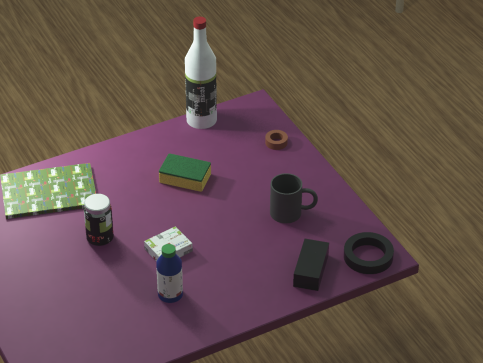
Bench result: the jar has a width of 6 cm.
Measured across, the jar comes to 6 cm.
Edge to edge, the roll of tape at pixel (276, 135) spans 5 cm.
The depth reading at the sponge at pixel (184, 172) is 336 cm.
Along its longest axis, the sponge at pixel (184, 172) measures 11 cm.
